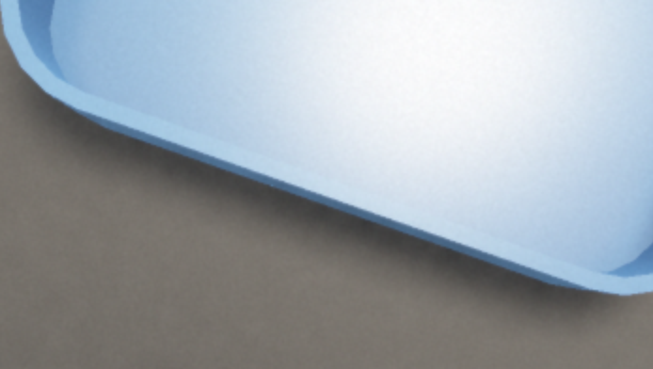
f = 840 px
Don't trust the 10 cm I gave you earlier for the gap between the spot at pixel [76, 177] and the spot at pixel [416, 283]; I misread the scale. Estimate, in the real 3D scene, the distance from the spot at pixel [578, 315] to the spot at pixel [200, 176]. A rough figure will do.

8 cm.

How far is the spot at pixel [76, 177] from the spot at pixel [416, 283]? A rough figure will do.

7 cm.

